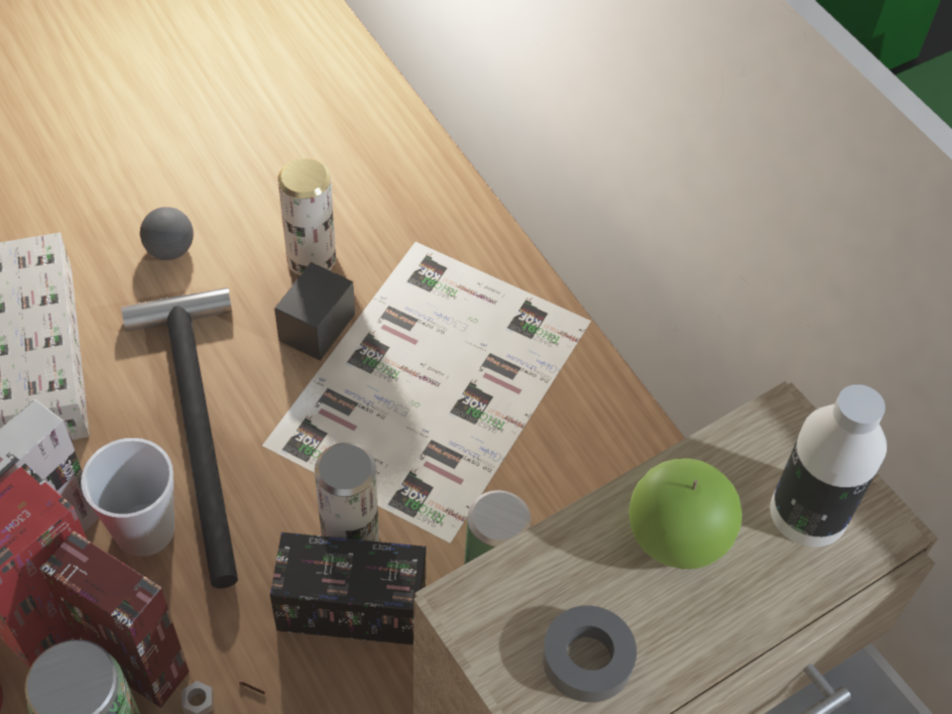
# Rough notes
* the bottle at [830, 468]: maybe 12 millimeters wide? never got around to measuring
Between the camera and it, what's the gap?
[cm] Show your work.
True span ≈ 5.4 cm
Opposite edges: (794, 446), (870, 483)
Span in pixels = √((870 - 794)² + (483 - 446)²) = 85 px
Focal length ≈ 1400 px
Depth = focal length × true span / span in pixels = 1400 × 5.4 / 85 = 88.9 cm
